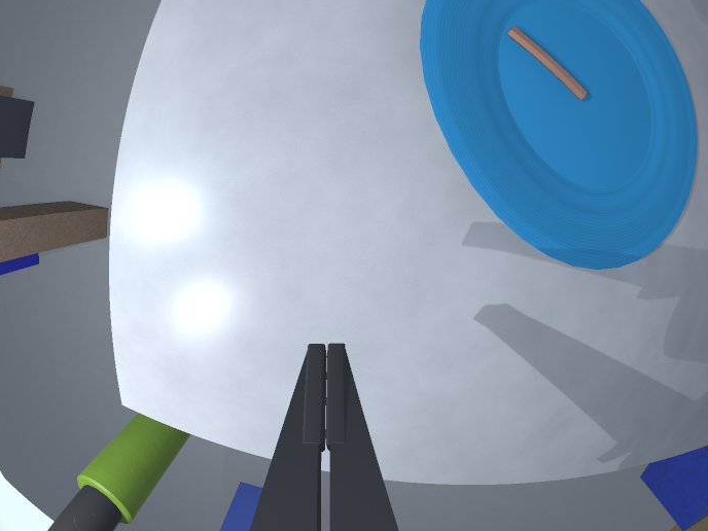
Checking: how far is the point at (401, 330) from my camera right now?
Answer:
197 mm.
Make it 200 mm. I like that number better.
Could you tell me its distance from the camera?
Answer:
197 mm.
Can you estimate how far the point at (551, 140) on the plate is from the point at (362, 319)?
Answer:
164 mm.
